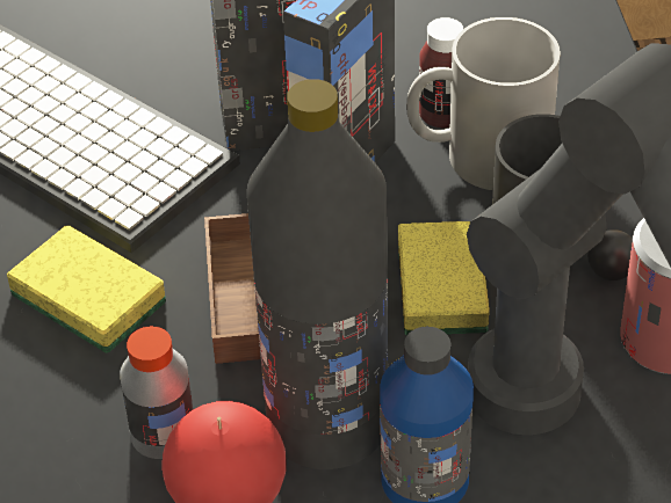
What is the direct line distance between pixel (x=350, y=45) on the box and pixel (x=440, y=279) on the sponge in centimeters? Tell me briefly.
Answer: Somewhere around 19.2cm.
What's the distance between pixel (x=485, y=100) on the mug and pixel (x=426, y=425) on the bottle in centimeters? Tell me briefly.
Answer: Just about 32.8cm.
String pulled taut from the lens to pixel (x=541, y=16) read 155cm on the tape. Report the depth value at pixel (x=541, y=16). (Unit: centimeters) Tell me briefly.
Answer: No need to estimate: it's 155cm.
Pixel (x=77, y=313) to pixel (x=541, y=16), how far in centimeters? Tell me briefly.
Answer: 53.9cm
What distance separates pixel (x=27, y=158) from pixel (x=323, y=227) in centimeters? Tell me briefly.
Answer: I get 45.6cm.
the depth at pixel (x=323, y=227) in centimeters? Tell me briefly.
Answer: Depth: 103.1cm.
